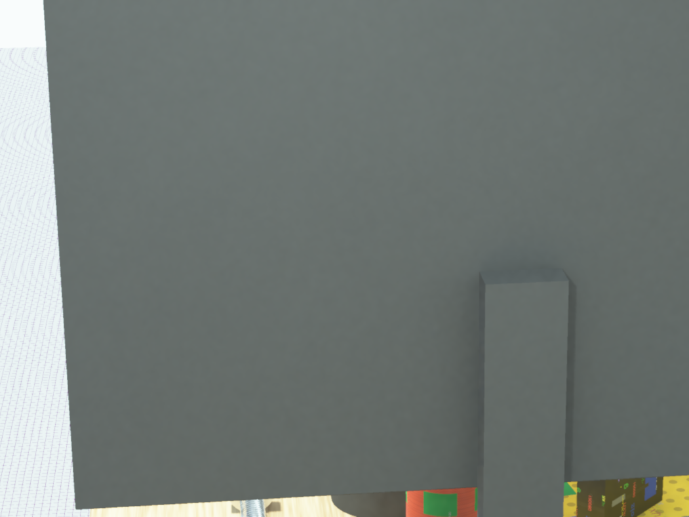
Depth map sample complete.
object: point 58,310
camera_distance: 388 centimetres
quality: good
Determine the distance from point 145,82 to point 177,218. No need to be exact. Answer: 9 centimetres
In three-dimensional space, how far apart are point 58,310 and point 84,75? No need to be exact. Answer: 268 centimetres
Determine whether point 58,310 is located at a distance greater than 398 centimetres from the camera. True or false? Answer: false
